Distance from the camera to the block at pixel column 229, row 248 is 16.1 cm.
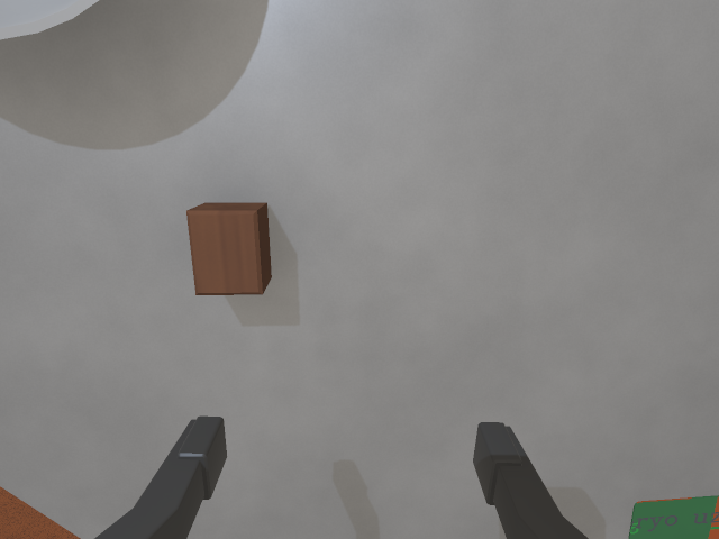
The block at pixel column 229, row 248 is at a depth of 16.1 cm.
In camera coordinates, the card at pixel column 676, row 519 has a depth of 23.9 cm.
